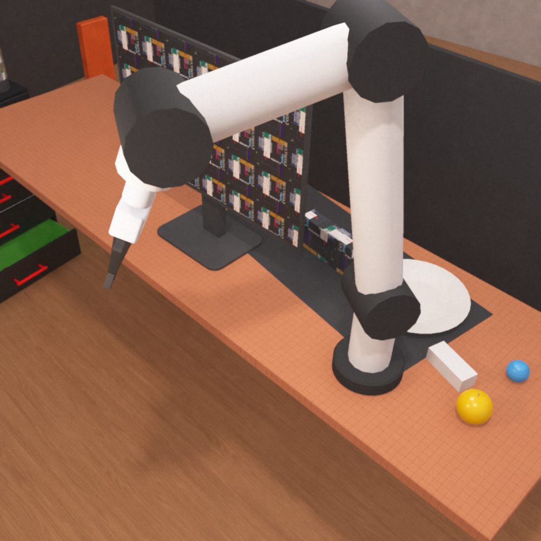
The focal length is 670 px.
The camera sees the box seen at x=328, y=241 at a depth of 152 centimeters.
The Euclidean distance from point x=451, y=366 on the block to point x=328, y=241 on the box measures 41 centimeters.
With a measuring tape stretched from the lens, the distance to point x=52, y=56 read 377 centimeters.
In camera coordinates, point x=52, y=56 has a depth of 377 centimeters.
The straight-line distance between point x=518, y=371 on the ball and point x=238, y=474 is 99 centimeters.
